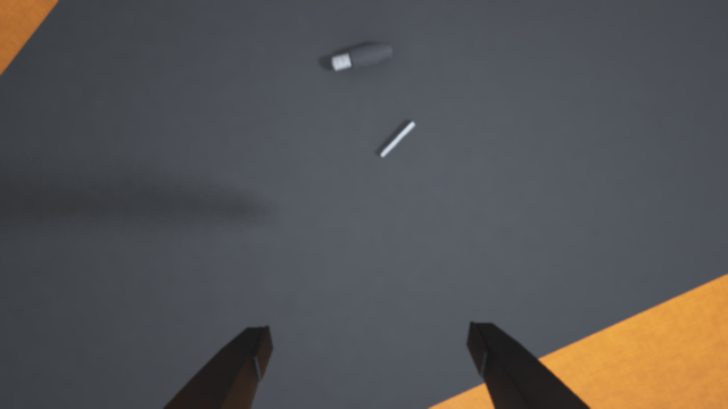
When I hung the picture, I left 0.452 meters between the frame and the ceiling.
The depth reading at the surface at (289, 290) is 0.263 meters.
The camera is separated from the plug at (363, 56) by 0.181 meters.
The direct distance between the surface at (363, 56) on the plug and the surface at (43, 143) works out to 0.268 meters.
